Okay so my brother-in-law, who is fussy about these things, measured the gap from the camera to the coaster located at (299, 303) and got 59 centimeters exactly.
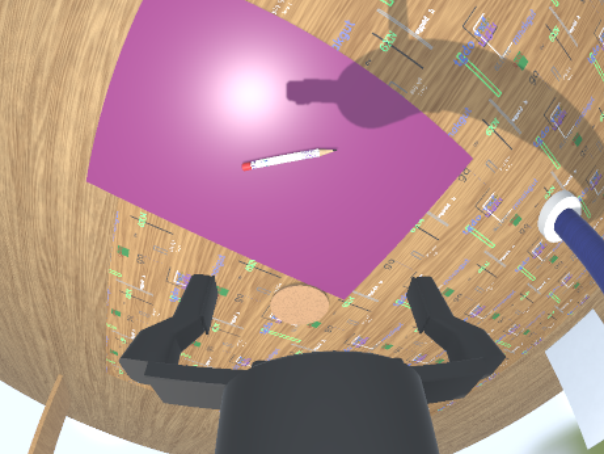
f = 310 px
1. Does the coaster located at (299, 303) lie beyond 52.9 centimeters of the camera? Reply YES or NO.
YES
